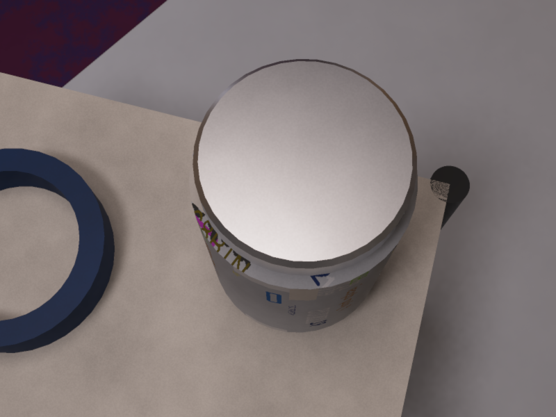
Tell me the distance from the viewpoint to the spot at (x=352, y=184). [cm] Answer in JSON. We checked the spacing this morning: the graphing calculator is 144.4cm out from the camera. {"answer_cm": 25.6}
